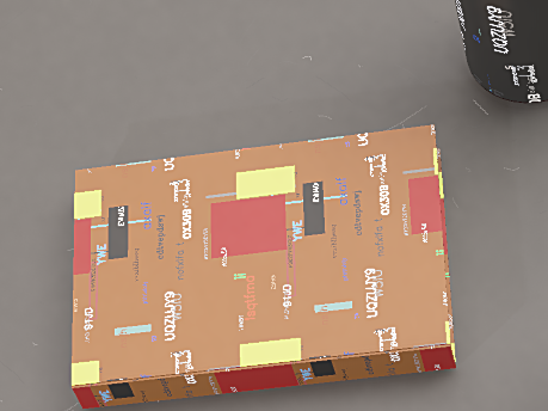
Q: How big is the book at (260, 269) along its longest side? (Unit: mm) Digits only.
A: 179
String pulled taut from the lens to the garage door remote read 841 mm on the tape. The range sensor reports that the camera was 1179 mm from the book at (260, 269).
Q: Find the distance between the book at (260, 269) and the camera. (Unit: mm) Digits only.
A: 1179
